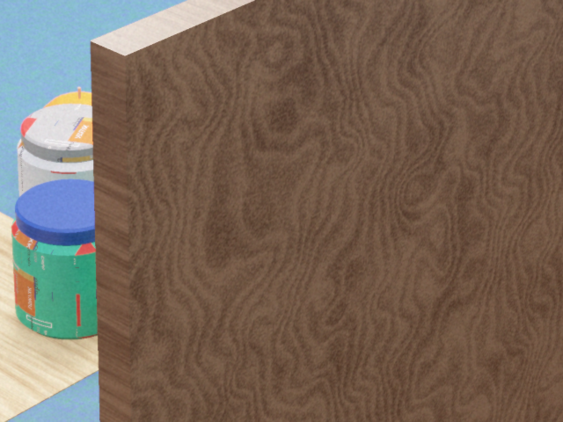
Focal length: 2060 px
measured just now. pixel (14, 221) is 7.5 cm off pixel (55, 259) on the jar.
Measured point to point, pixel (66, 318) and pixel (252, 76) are 93.1 cm apart.
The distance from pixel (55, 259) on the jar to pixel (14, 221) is 7.5 cm.
